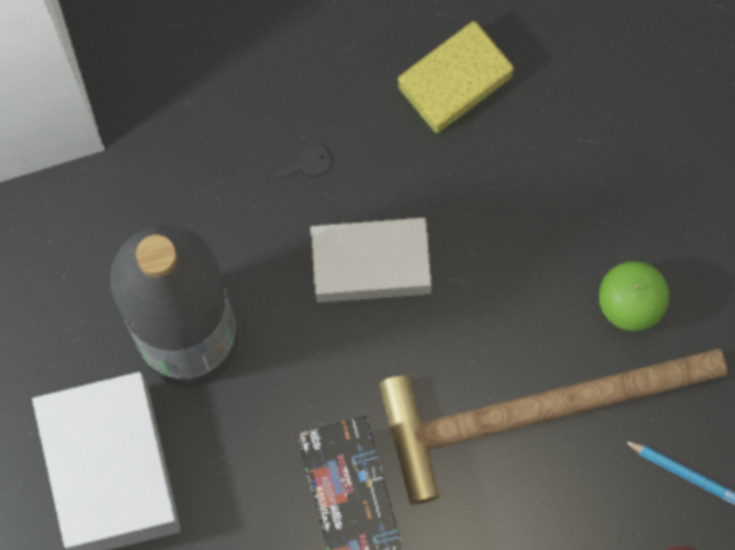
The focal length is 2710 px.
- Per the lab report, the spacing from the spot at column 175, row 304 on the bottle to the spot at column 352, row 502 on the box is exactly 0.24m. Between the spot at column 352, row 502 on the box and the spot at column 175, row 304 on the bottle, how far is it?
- 0.24m.
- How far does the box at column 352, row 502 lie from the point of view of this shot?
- 2.12m.
